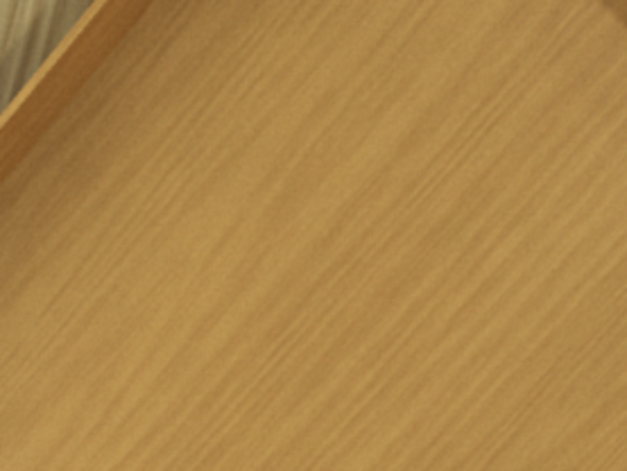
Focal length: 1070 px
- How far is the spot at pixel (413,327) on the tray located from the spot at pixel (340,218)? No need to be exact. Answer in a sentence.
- My estimate is 0.04 m.
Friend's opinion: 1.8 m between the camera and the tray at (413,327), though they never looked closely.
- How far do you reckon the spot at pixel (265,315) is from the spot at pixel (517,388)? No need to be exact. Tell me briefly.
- Just about 0.07 m.
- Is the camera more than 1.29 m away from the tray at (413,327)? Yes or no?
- no
